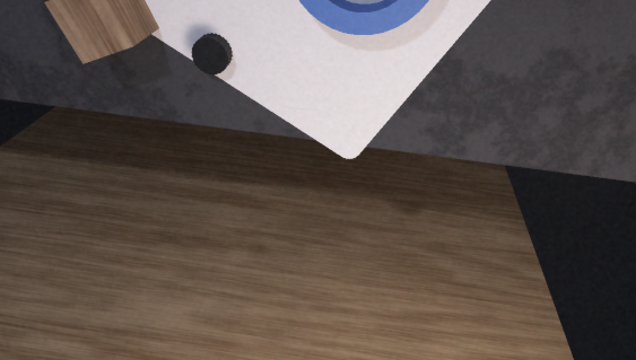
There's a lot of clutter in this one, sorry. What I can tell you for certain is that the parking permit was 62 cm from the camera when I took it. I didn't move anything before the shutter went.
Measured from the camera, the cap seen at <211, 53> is 37 cm away.
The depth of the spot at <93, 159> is 88 cm.
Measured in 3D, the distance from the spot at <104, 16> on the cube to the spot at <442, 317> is 53 cm.
